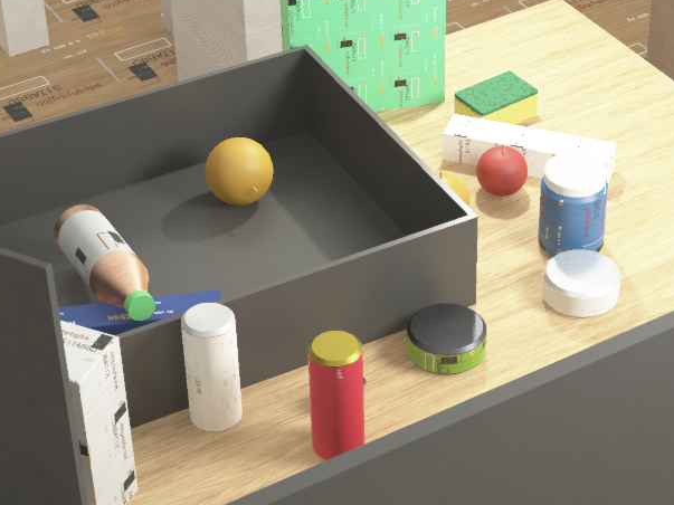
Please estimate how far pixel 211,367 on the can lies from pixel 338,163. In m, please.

Estimated: 0.5 meters.

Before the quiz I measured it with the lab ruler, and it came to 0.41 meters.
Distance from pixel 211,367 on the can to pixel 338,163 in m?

It comes to 0.41 meters.

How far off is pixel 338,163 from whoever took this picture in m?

The depth is 1.92 meters.

